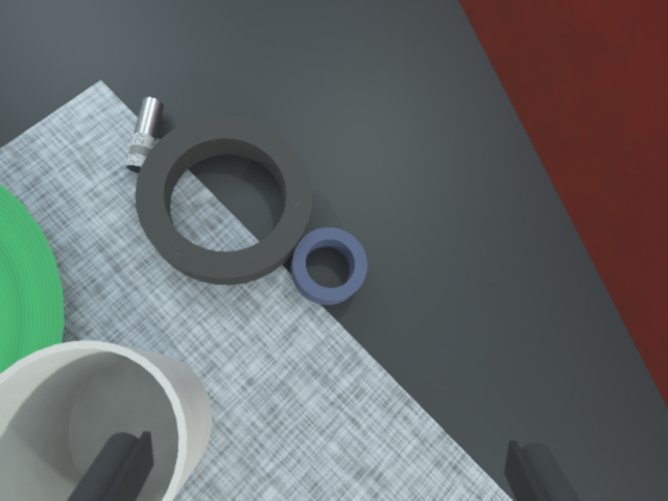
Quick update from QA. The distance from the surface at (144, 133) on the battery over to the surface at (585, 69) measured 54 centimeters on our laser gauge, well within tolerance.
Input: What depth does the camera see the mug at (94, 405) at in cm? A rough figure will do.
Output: 34 centimeters
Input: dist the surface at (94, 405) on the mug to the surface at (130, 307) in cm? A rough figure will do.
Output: 7 centimeters
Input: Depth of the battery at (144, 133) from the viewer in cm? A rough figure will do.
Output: 38 centimeters
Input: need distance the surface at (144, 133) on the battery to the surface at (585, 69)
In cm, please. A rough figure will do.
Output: 54 centimeters
